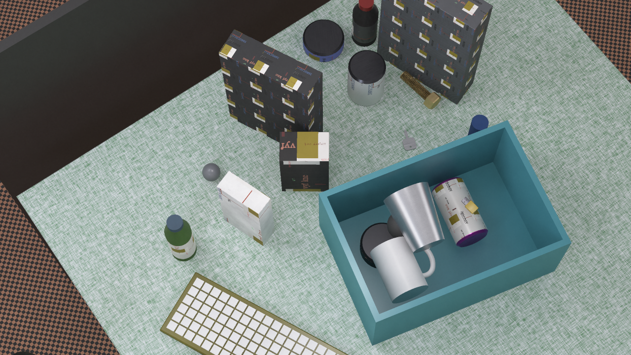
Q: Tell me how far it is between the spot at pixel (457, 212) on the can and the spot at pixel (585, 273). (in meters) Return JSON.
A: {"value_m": 0.27}
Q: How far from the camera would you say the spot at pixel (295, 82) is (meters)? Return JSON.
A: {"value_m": 2.1}
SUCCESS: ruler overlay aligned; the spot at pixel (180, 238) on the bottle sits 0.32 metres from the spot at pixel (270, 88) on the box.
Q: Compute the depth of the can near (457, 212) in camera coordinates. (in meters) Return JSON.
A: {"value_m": 2.24}
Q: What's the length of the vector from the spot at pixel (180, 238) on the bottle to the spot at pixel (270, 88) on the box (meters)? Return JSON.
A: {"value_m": 0.32}
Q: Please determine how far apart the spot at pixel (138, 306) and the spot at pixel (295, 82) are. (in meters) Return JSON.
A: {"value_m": 0.53}
